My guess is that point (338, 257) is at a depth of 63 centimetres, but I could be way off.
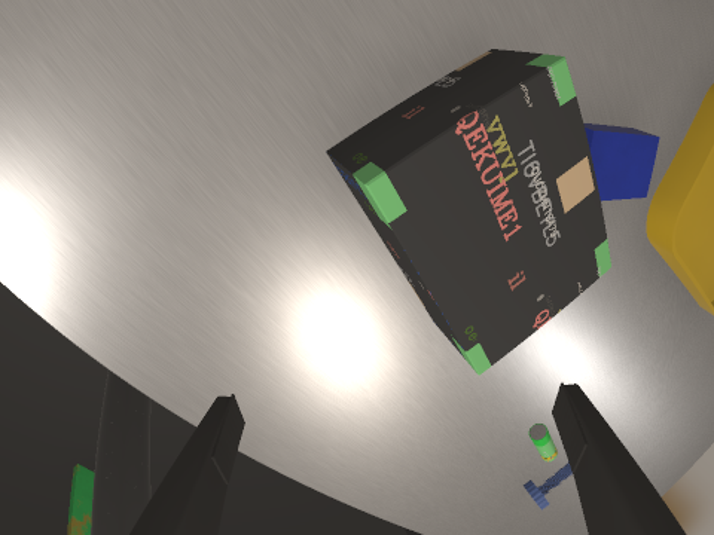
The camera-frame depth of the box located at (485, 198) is 16.7 centimetres.
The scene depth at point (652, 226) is 29.3 centimetres.
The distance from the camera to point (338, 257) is 22.1 centimetres.
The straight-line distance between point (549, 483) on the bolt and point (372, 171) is 44.2 centimetres.
